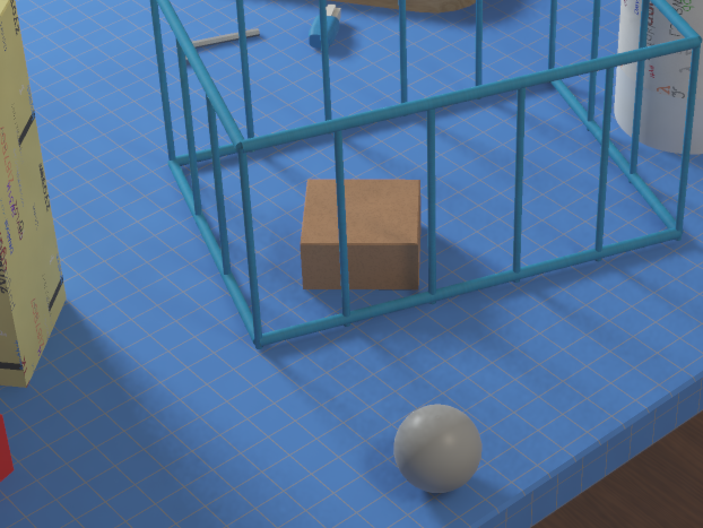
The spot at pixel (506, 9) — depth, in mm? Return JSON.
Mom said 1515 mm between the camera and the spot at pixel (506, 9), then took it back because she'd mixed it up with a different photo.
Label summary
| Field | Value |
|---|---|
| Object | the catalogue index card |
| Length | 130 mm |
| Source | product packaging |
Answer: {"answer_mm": 1254}
